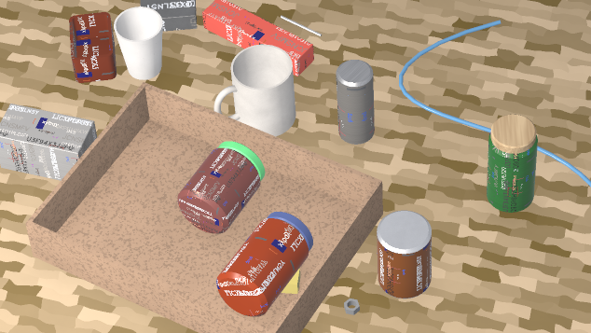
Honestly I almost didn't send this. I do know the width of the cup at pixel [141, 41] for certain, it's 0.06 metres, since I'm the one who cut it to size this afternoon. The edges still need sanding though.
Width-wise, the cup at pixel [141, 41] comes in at 0.06 metres.
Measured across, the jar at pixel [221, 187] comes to 0.08 metres.
